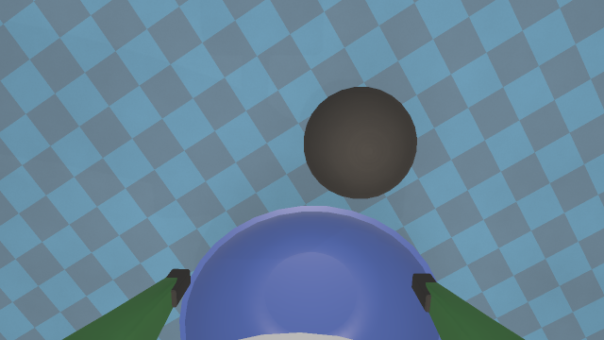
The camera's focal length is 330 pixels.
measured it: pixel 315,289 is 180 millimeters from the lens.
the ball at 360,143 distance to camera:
120 millimeters
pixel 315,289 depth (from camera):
180 millimeters
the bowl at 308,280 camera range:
179 millimeters
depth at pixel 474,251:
179 millimeters
